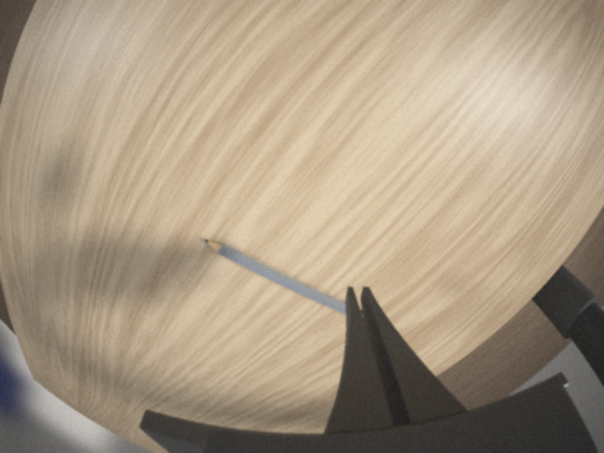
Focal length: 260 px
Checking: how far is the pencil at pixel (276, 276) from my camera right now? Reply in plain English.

It's about 181 millimetres away.

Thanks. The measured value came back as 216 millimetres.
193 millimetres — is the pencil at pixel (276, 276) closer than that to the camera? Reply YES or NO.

NO.

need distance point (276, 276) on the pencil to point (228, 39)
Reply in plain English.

I get 188 millimetres.

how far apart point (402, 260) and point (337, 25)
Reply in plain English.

Straight line: 197 millimetres.

